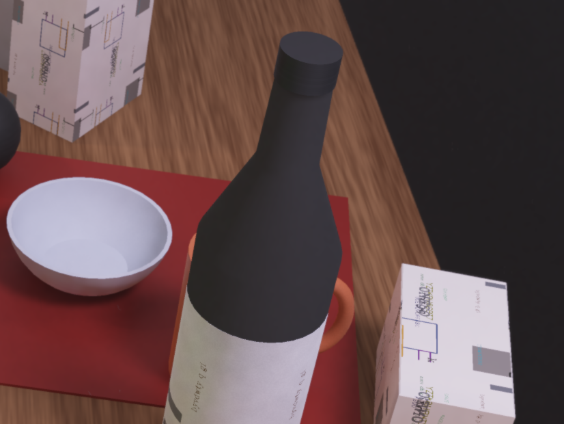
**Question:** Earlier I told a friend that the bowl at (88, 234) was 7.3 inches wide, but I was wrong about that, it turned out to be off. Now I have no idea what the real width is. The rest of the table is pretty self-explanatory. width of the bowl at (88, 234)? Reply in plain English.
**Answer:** The true width of the bowl at (88, 234) is 4.3 inches.

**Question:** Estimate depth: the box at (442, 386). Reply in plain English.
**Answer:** Seen from the camera, the box at (442, 386) lies at a depth of 34.1 inches.

